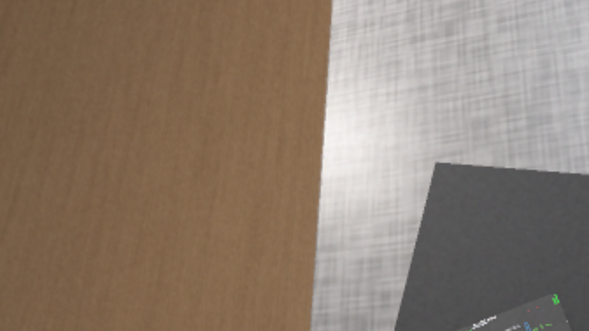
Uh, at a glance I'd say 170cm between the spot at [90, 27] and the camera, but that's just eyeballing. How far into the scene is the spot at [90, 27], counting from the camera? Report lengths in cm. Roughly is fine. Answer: 219cm
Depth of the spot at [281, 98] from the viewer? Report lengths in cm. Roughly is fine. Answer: 176cm
